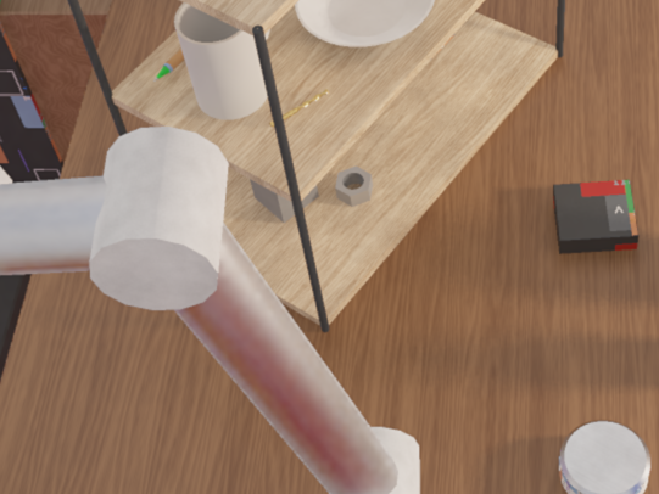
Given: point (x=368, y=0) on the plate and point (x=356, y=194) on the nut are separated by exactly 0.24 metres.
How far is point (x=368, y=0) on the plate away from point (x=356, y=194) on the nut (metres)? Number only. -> 0.24
